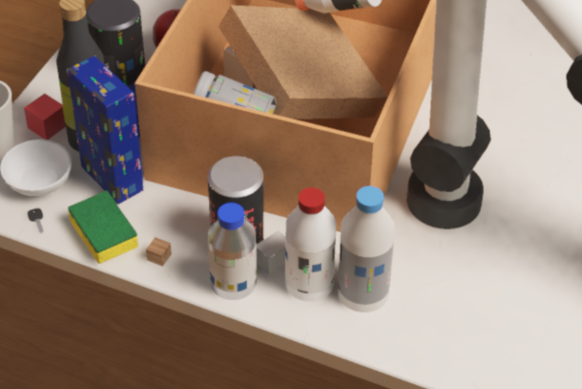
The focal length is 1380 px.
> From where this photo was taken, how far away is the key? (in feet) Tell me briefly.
Its depth is about 5.7 ft.
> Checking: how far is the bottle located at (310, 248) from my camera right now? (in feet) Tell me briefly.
Looks like 5.2 ft.
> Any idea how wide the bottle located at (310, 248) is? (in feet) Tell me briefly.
0.2 ft, roughly.
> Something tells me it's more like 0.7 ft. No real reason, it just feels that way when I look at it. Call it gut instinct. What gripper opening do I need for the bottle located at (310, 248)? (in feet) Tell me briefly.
0.2 ft or so.
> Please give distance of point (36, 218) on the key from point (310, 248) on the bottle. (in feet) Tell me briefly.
Around 1.2 ft, point to point.
